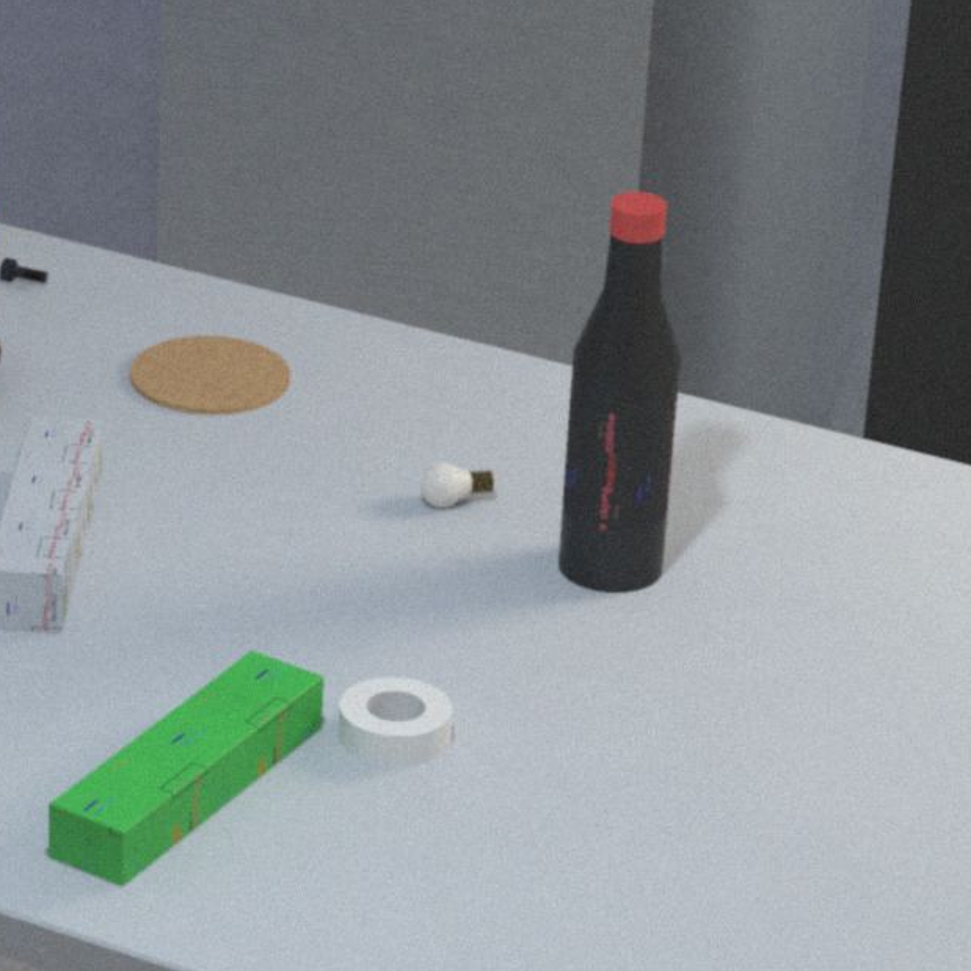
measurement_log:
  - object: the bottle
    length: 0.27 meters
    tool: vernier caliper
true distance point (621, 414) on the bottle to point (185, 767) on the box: 0.41 meters
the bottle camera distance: 2.85 meters
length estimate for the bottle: 0.27 meters
